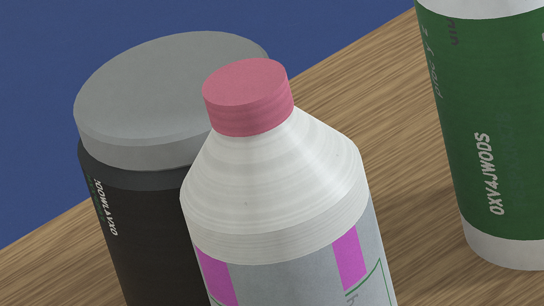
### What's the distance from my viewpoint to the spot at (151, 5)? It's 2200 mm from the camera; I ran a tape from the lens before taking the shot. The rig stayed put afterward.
2200 mm.

